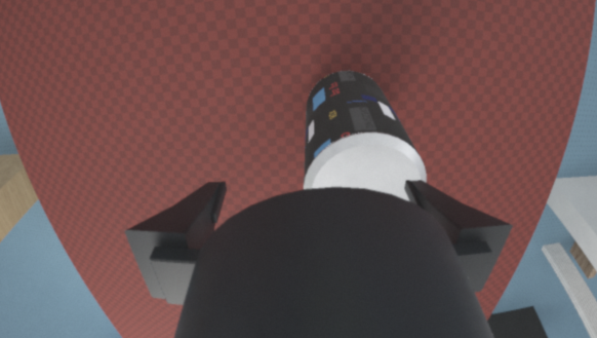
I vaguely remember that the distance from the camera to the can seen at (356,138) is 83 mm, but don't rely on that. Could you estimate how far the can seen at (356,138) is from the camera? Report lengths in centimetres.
About 15.9 centimeters
